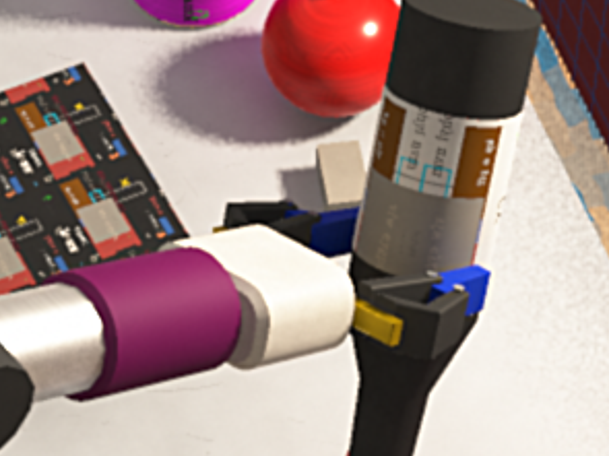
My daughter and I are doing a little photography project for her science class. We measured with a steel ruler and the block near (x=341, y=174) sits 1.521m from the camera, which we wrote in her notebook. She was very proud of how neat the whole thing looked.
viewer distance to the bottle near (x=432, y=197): 1.251m
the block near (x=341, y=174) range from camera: 1.521m
